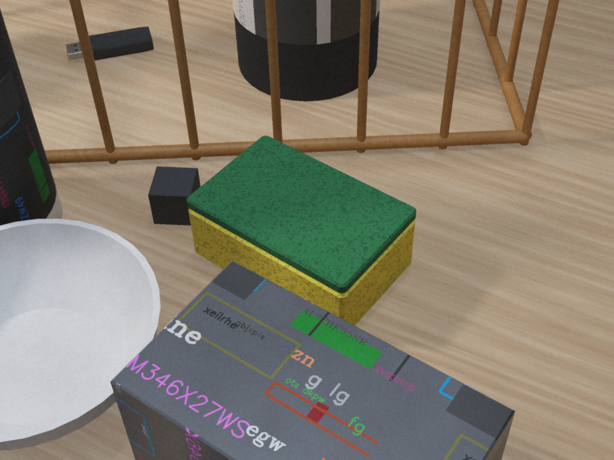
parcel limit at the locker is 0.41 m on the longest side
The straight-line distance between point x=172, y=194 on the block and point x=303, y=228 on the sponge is 0.079 m.
